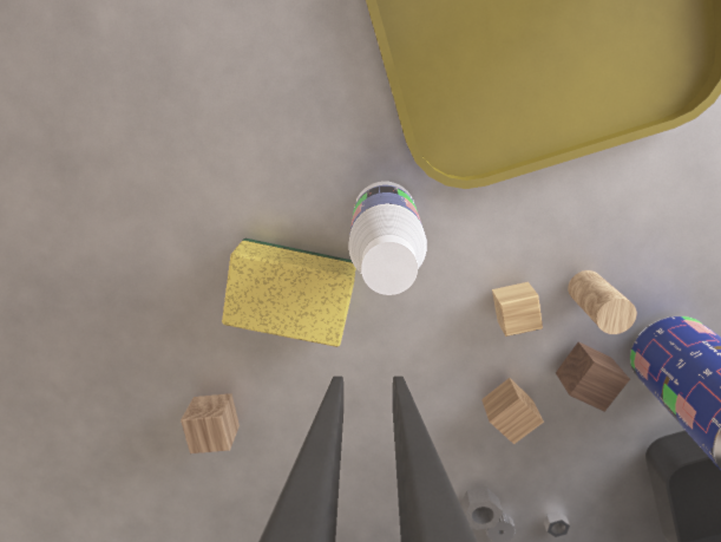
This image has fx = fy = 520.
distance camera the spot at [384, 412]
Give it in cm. Approx. 45.7cm
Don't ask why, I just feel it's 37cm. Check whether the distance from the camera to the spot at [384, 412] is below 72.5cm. Yes
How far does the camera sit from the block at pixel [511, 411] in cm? Approx. 41.7cm
